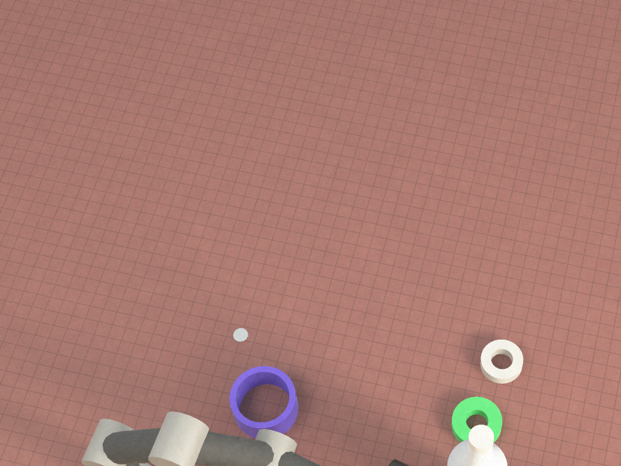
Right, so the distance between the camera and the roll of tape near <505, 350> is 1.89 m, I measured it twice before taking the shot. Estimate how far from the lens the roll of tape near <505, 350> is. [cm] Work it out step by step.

Depth = 189.0 cm, as given
Answer: 189.0 cm
